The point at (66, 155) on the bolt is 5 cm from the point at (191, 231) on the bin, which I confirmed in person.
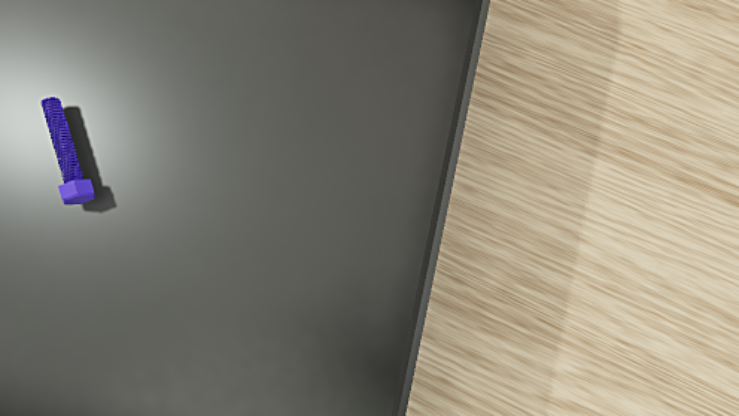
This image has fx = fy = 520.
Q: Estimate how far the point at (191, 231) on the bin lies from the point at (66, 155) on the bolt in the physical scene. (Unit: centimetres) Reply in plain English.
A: Straight-line distance, the point at (66, 155) on the bolt to the point at (191, 231) on the bin: 5 cm.
